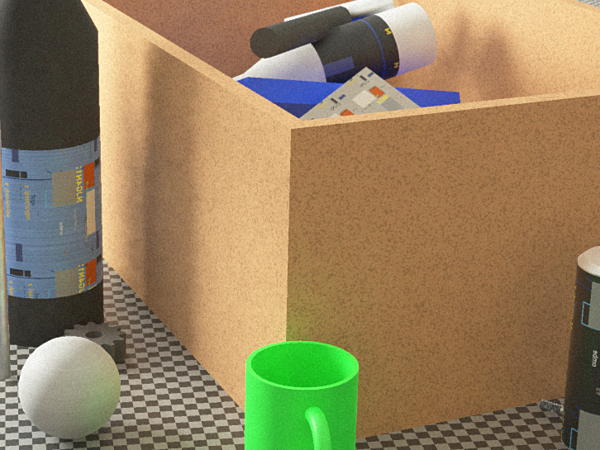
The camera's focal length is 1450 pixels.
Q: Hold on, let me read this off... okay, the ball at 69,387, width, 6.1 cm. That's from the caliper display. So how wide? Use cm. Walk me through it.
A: True span = 6.1 cm (as stated)
No estimate is needed, so the answer is 6.1 cm.
